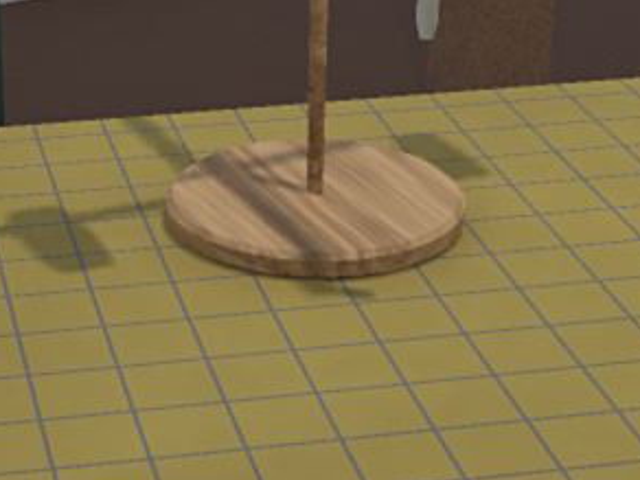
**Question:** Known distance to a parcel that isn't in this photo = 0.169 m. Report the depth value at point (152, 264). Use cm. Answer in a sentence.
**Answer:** Seen from the camera, point (152, 264) lies at a depth of 91 centimetres.

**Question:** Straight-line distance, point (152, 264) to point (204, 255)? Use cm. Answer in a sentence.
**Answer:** Point (152, 264) and point (204, 255) are 2.5 centimetres apart.

